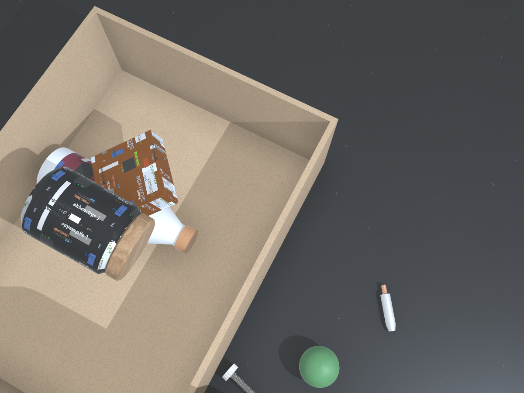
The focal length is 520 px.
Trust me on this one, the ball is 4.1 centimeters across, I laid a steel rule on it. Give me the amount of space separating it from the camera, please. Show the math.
Physical span = 4.1 cm (as stated)
Edge pixels: (299, 366), (339, 366)
Span in the image = 339 − 299 = 40 px
Depth = focal length × physical span ÷ span in the image = 520 × 4.1 ÷ 40 = 53.3 cm
